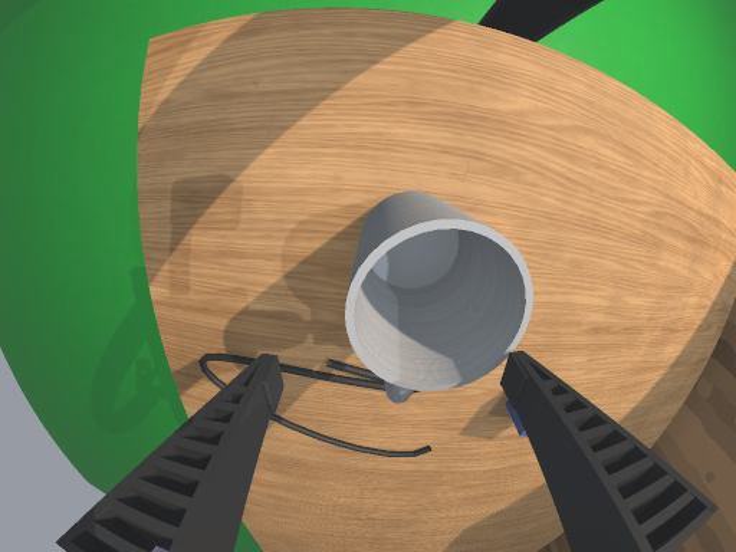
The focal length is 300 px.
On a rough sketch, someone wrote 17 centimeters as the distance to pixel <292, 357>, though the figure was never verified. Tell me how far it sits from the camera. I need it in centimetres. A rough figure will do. 23 centimeters
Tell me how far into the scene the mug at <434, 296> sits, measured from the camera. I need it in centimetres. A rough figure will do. 18 centimeters
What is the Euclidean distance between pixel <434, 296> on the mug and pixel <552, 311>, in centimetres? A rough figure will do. 11 centimeters
